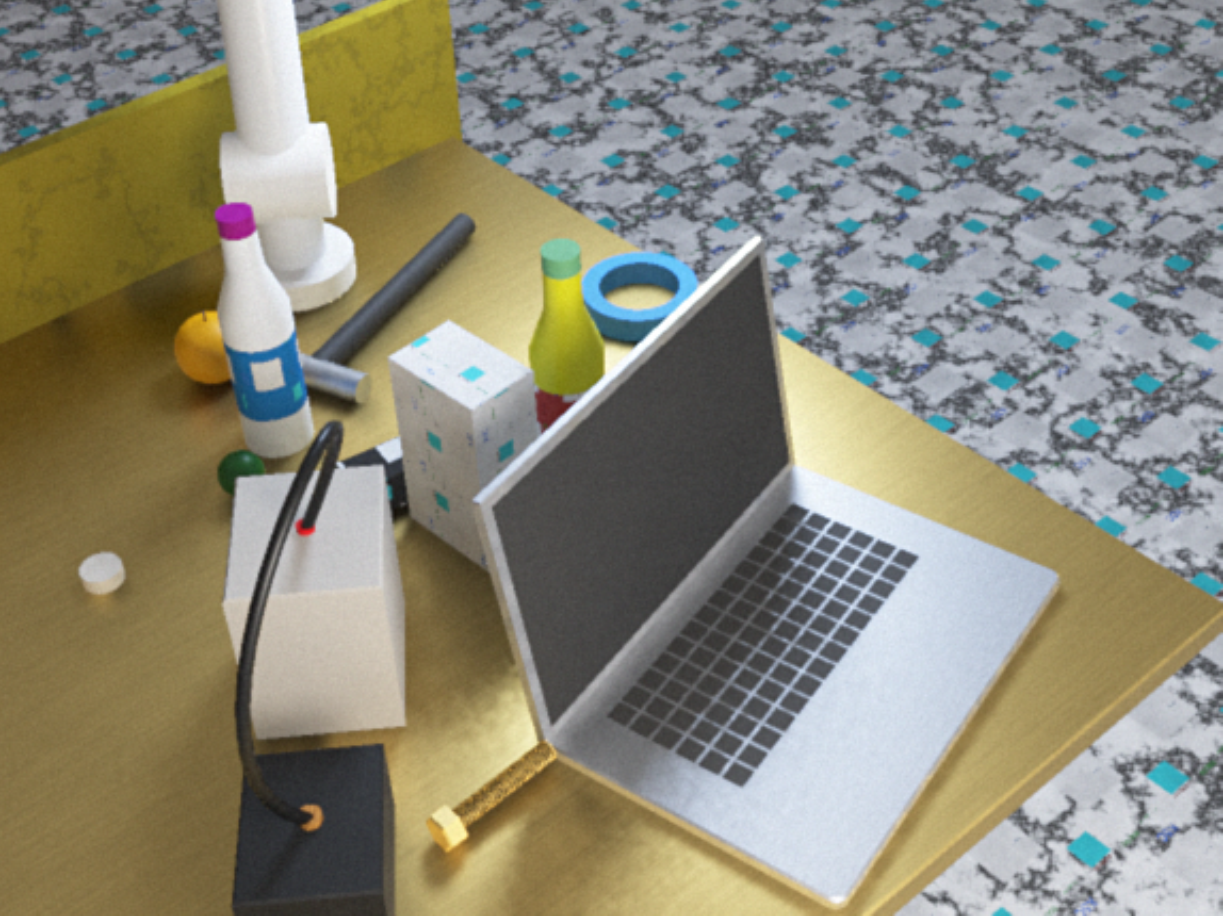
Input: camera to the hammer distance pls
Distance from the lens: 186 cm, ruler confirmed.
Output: 186 cm.
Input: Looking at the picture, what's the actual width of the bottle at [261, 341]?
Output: 7 cm.
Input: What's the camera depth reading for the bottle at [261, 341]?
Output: 163 cm.
